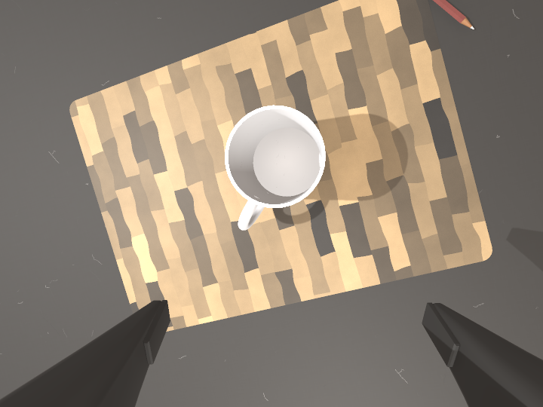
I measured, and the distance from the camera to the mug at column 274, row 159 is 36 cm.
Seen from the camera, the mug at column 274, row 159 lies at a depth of 36 cm.
